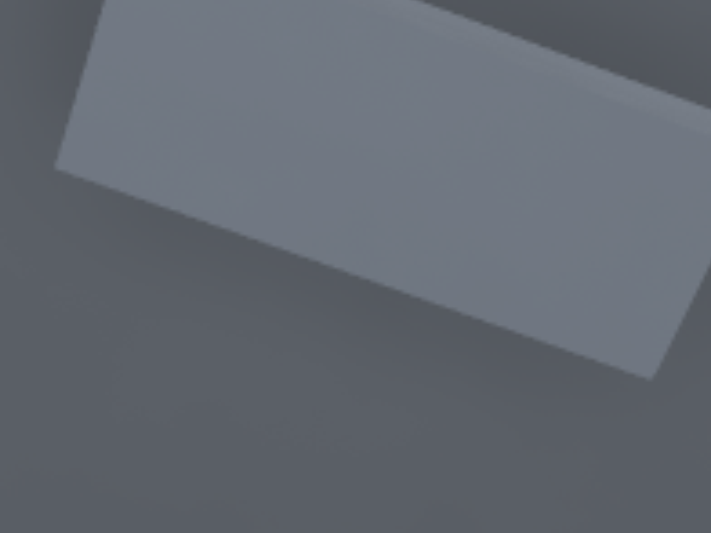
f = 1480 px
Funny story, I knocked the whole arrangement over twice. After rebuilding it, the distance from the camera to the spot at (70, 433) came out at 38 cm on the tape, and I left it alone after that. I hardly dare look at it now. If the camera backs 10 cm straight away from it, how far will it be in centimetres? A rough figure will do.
That comes to 48 cm.
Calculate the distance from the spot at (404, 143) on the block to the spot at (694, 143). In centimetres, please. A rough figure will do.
6 cm
